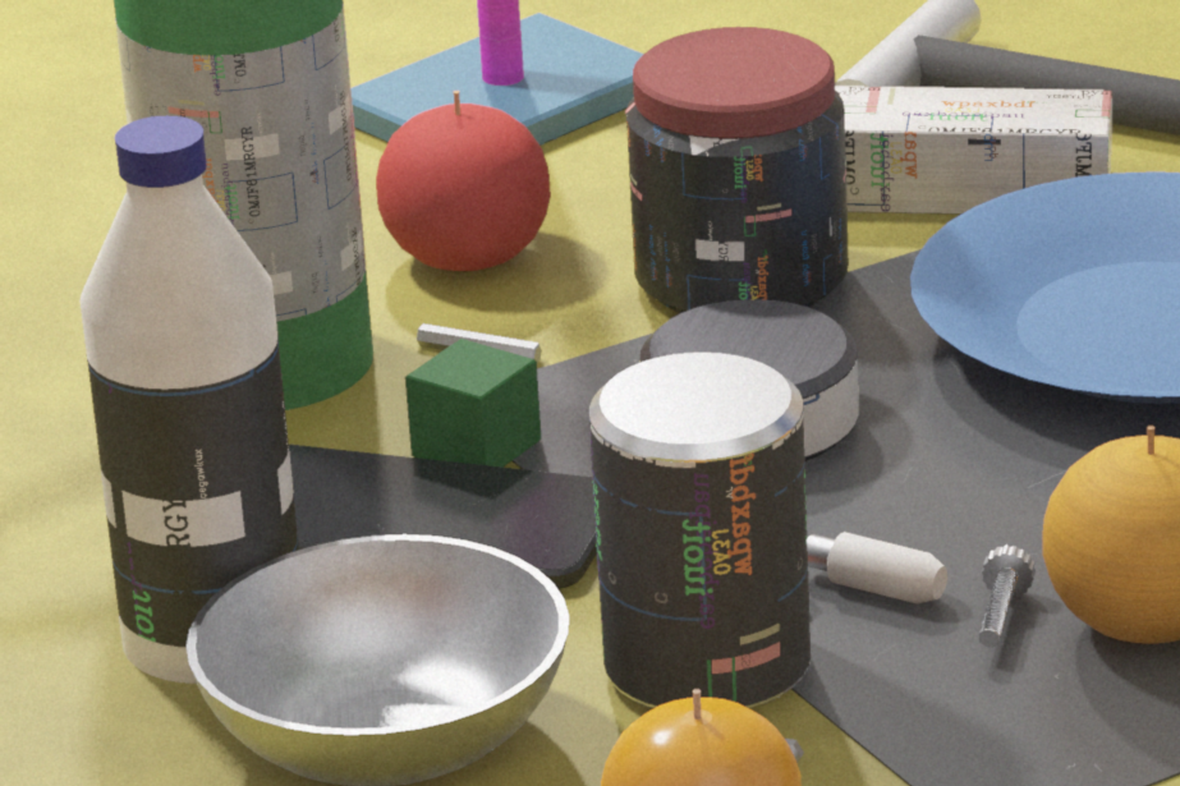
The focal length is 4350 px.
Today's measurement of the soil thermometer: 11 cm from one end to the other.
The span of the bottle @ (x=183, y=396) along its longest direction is 17 cm.
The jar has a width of 9 cm.
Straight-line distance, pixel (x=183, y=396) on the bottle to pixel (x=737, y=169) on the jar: 32 cm.
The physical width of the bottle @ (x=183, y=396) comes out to 7 cm.
